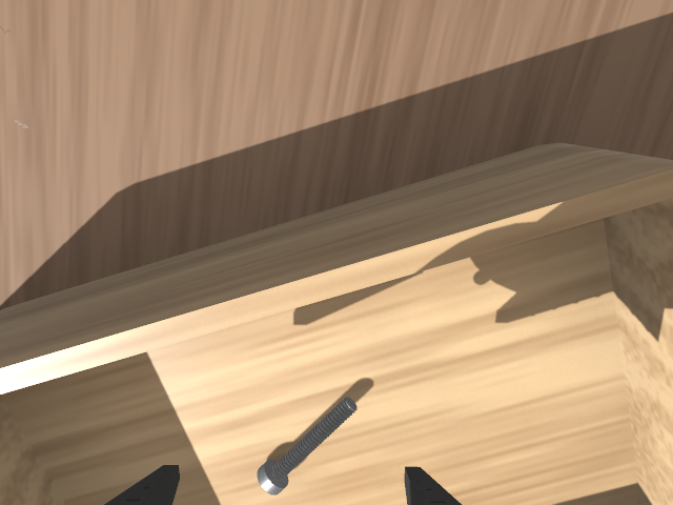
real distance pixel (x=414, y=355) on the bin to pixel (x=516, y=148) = 0.076 m
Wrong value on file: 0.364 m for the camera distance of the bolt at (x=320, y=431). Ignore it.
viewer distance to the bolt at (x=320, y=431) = 0.163 m
